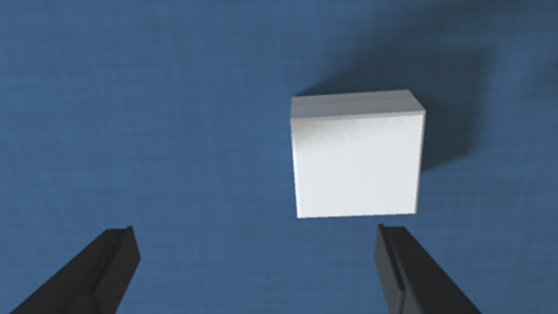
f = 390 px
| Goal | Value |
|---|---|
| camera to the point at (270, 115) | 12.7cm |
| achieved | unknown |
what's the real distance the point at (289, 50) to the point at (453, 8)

~5.3cm

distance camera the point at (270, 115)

~14cm

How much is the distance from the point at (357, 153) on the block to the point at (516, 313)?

~12.7cm

